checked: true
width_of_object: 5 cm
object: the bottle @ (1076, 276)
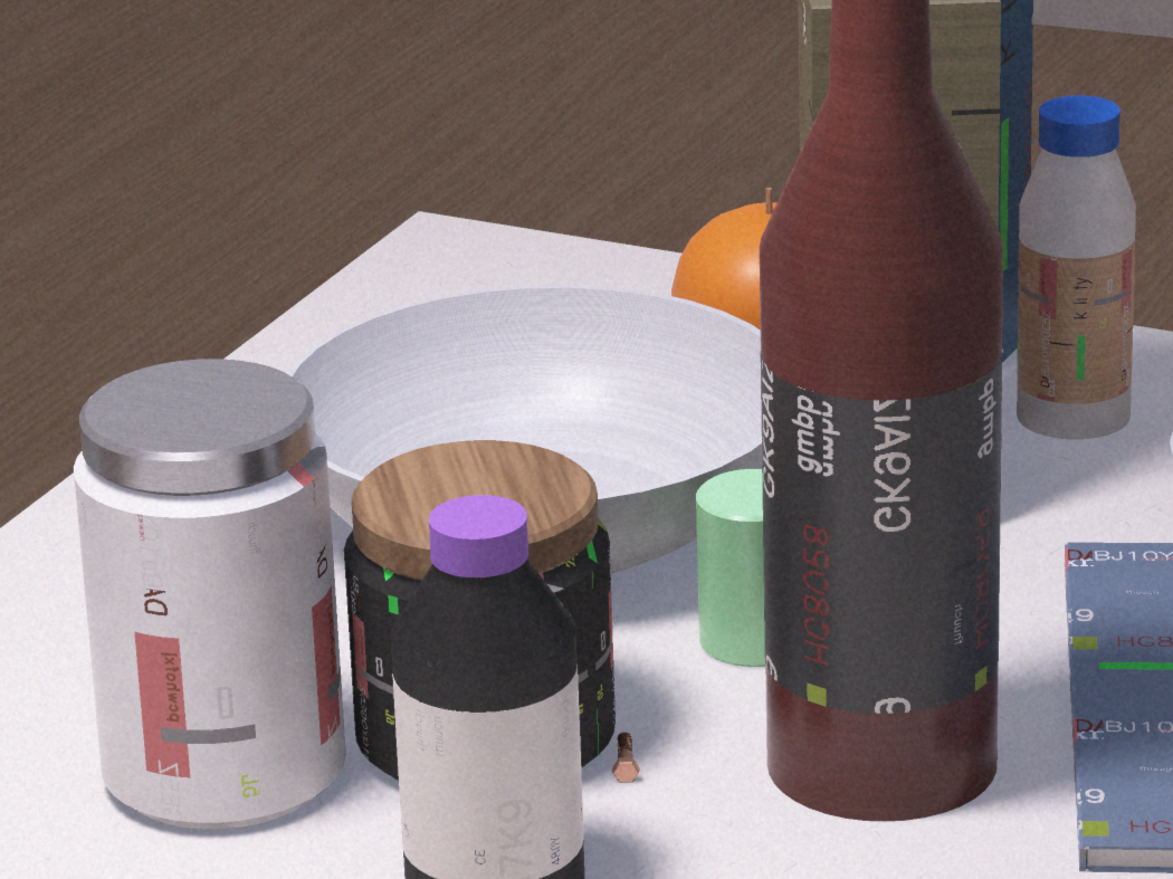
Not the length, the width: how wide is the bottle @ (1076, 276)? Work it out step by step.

Real span = 5.0 cm, as given
There's nothing to calculate: the width is 5.0 cm.
